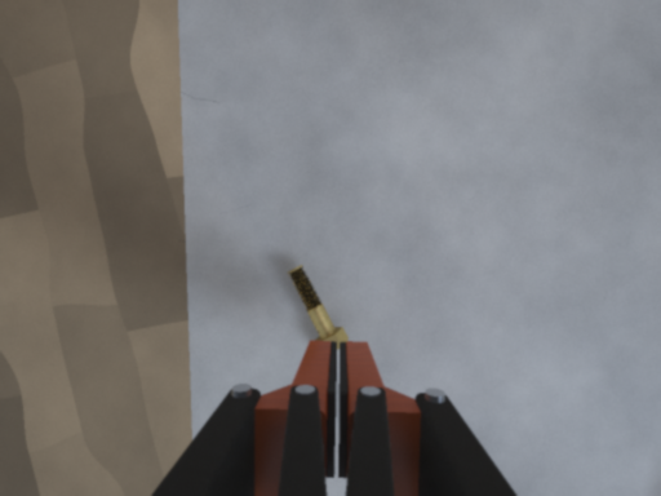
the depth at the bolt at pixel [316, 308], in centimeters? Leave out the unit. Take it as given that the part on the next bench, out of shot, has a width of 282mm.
17
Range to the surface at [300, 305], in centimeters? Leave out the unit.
18
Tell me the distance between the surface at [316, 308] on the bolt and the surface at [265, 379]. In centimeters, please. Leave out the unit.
4.4
